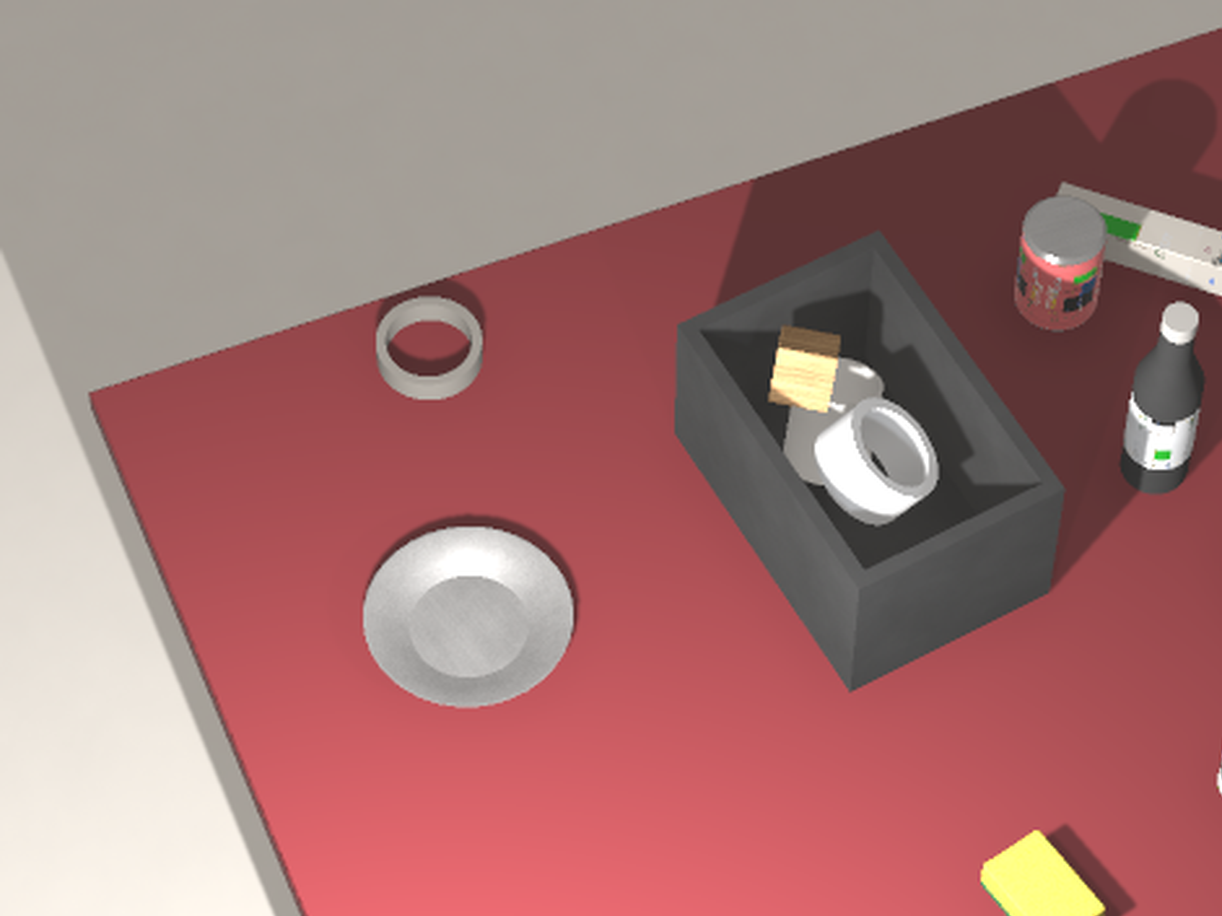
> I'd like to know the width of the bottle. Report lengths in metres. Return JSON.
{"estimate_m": 0.06}
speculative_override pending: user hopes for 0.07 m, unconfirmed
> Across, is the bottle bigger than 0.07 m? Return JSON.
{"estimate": false}
